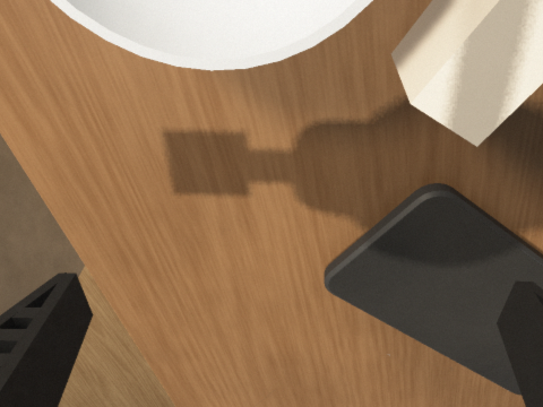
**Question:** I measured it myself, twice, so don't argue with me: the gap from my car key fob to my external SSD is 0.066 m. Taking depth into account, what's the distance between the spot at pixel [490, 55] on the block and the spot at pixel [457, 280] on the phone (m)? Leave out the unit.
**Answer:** 0.118

